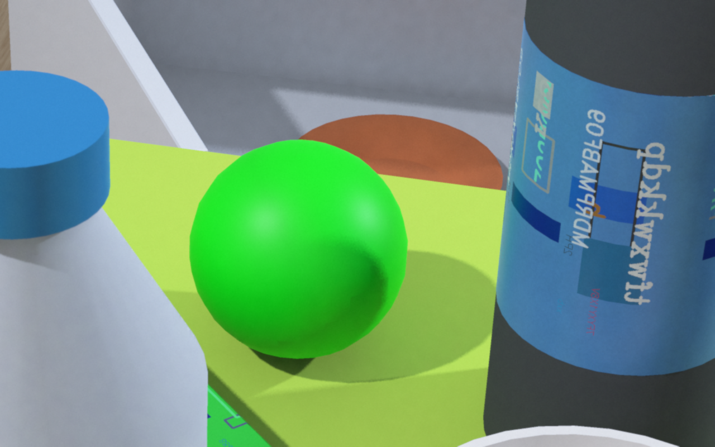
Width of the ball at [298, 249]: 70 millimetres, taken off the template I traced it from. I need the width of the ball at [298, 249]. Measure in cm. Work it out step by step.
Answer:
Actual size ≈ 7.0 cm (your figure)
No estimate is needed, so the answer is 7.0 cm.
